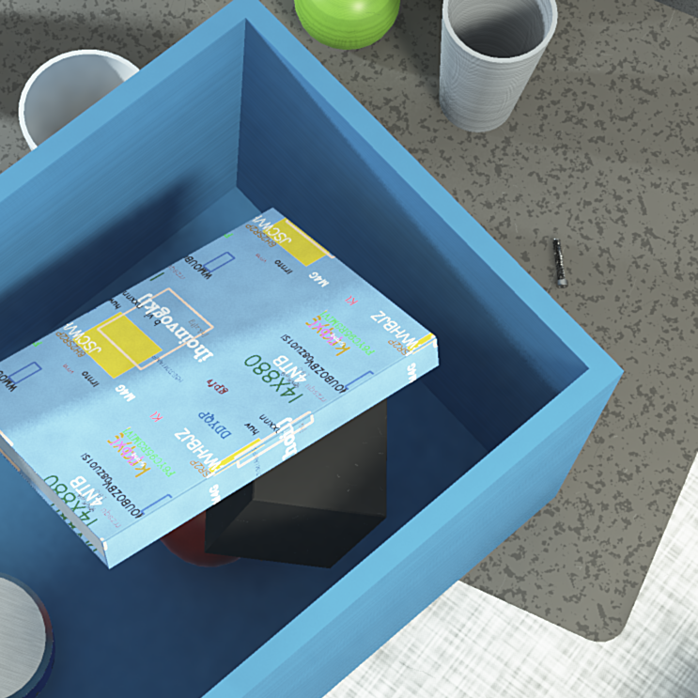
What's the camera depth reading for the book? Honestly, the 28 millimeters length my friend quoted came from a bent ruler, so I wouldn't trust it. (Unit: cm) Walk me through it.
Actual size ~ 21.5 cm
Edges: (27, 481), (358, 276)
Size in pixels = sqrt((358 - 27)**2 + (481 - 276)**2) = 389 px
Focal length ~ 2150 px
Depth = focal length * actual size / size in pixels = 2150 * 21.5 / 389 = 118.8 cm
